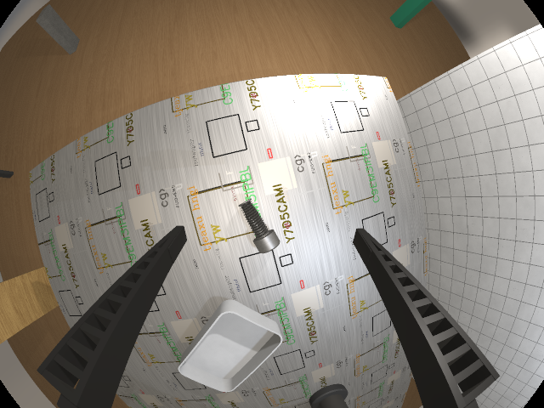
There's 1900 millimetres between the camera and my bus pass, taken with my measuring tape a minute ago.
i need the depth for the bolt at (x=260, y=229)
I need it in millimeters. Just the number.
249
